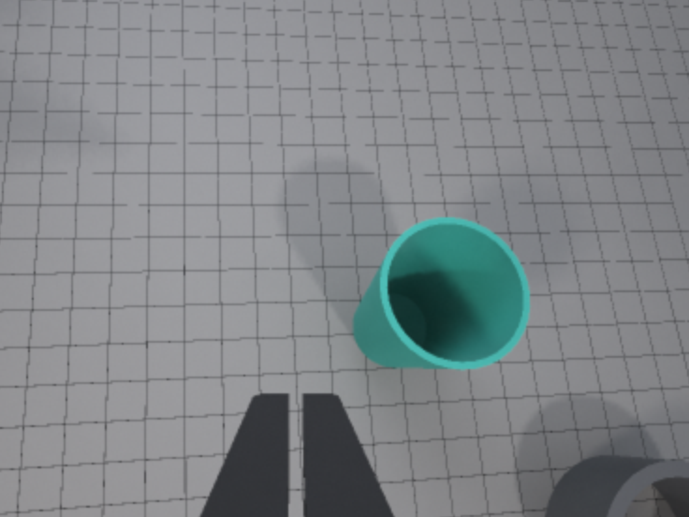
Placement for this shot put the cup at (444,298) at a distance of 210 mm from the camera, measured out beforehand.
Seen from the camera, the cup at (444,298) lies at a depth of 210 mm.
